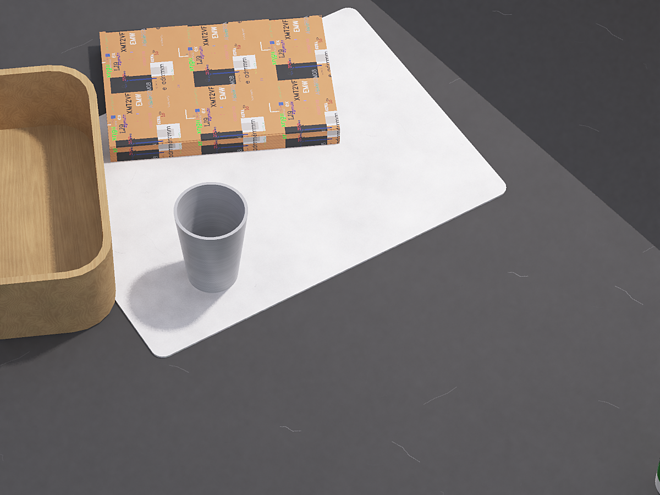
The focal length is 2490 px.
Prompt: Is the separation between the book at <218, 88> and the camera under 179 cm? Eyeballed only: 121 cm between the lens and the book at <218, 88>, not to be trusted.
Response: no

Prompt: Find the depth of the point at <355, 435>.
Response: 227 cm

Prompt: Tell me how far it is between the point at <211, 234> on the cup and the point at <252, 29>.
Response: 28 cm

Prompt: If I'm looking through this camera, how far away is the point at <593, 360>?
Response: 233 cm

